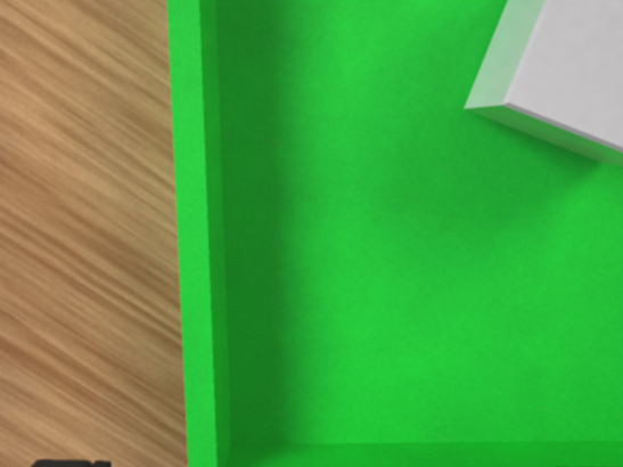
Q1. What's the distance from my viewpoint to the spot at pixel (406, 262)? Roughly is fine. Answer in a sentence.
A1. I'd estimate 15 centimetres.

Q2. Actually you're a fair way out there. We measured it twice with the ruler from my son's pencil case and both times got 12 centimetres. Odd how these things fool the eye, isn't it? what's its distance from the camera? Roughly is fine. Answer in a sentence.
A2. The stated value is 12 centimetres.

